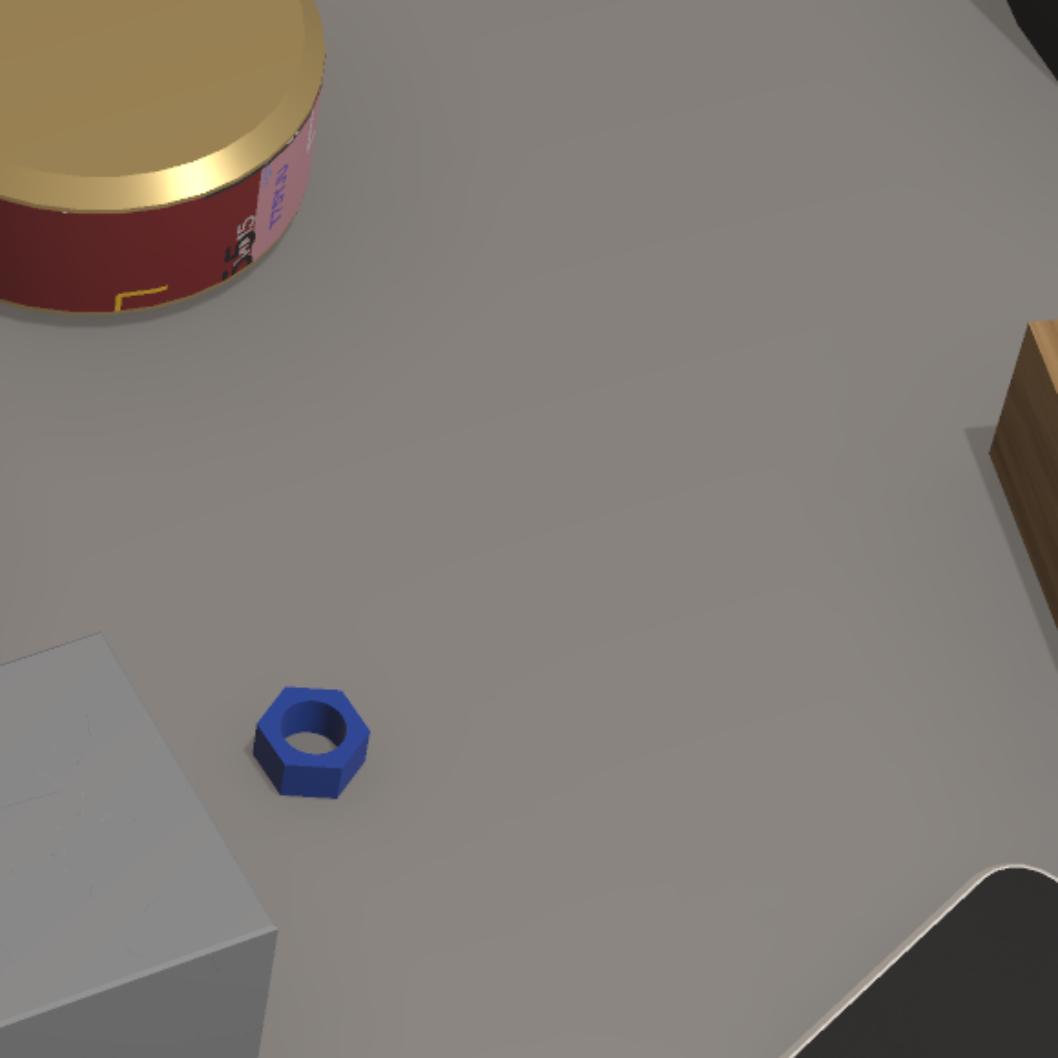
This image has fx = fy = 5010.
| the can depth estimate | 87.4 cm |
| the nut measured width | 1.8 cm |
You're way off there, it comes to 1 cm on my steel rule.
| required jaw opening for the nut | 1 cm |
